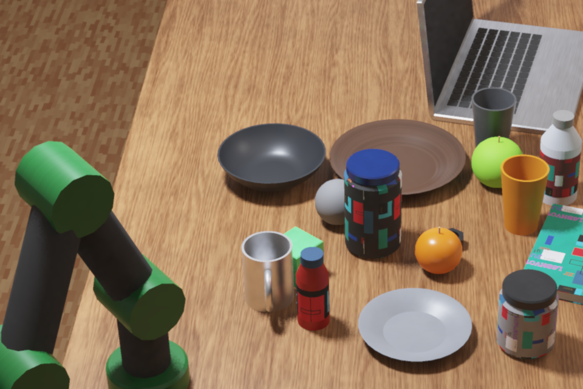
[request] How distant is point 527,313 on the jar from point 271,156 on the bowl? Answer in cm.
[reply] 59 cm.
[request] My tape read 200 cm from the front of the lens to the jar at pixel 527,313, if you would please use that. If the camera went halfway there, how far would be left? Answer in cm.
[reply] 100 cm.
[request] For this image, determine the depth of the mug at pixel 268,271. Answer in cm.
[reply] 210 cm.
